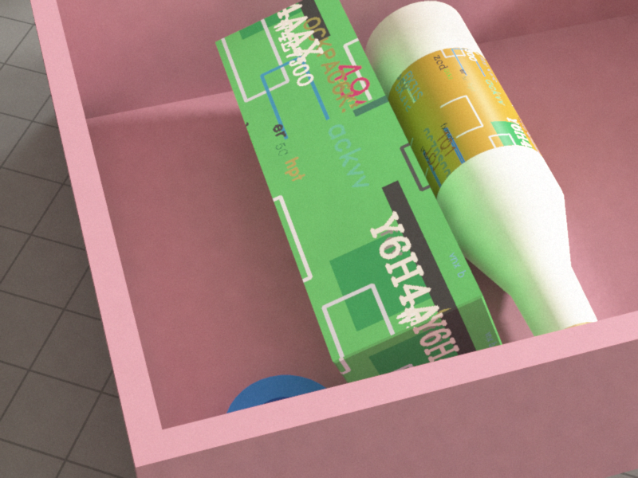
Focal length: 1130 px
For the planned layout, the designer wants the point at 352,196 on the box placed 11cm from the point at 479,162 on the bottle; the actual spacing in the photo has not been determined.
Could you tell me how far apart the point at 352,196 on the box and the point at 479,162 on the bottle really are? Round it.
About 8cm

